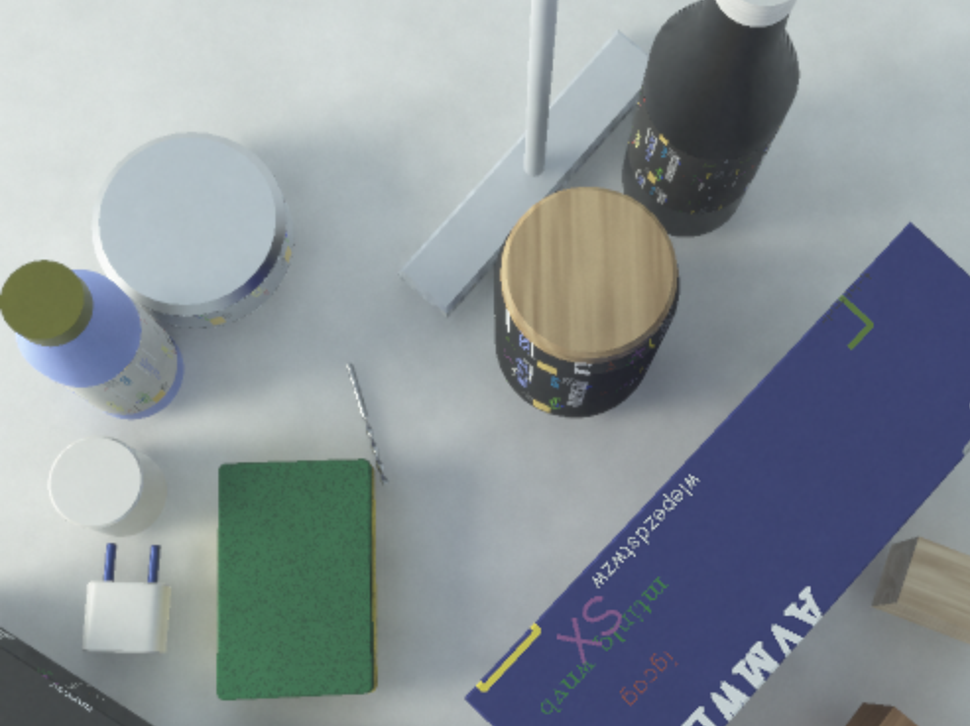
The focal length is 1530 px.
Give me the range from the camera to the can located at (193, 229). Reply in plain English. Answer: I'd estimate 67.6 centimeters.
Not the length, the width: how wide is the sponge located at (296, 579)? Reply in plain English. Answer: The sponge located at (296, 579): about 6.6 centimeters.
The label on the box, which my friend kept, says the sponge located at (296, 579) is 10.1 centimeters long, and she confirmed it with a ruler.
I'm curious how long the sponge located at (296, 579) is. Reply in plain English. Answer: 10.1 centimeters.
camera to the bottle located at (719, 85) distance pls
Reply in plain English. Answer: That's 57.3 centimeters.
